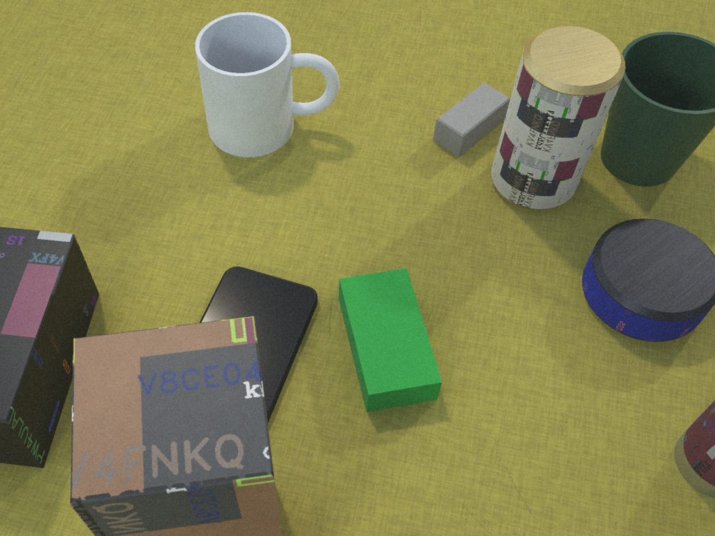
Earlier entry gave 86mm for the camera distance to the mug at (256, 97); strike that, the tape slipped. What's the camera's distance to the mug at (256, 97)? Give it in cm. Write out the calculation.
Physical span ≈ 10.2 cm
Endpoints: (202, 91), (336, 70)
Span in pixels = √((336 - 202)² + (91 - 70)²) = 136 px
Focal length ≈ 800 px
Depth = focal length · physical span / span in pixels = 800 · 10.2 / 136 = 60.0 cm
